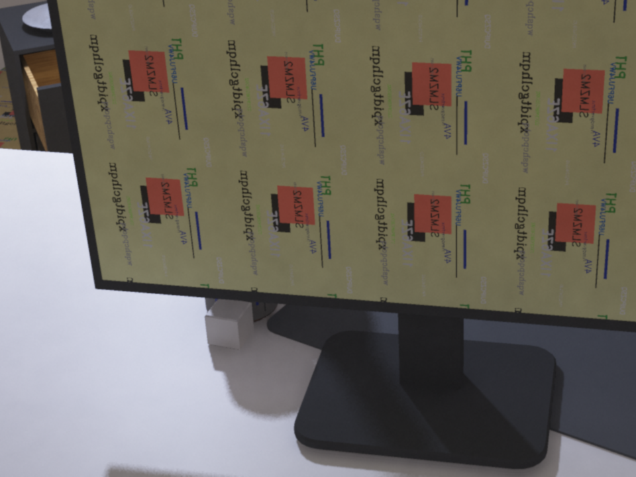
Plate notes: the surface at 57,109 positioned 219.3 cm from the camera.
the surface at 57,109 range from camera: 219.3 cm
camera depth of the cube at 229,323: 122.7 cm
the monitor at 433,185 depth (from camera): 103.6 cm
